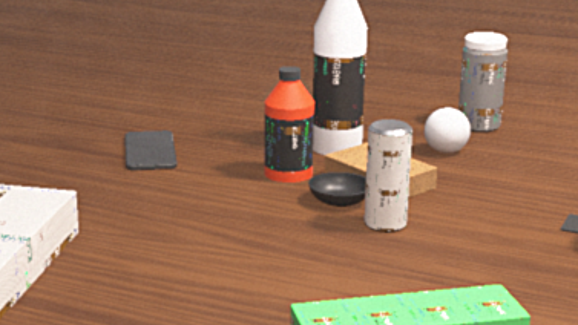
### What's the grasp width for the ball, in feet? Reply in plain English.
Around 0.2 ft across.

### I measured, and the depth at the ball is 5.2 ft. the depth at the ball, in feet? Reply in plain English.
Based on your figure, 5.2 ft.

